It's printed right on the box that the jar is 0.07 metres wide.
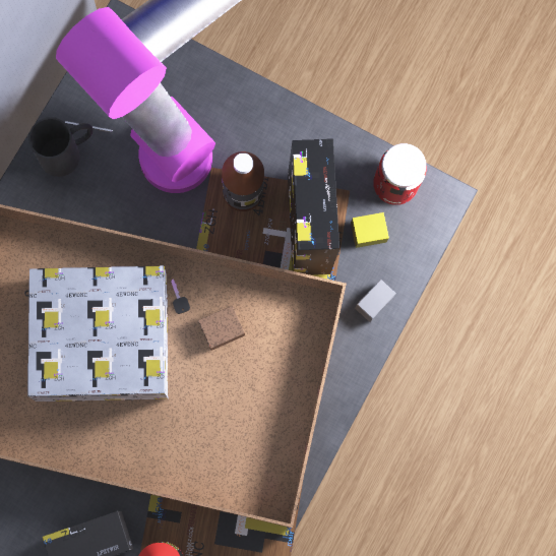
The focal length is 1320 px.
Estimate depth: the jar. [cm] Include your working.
Physical size ≈ 7.0 cm, as given
Endpoints: (379, 164), (420, 184)
Size in the image = sqrt((420 - 379)^2 + (184 - 164)^2) = 46 px
Distance from the camera = focal length * physical size / size in the image = 1320 * 7.0 / 46 = 200.9 cm
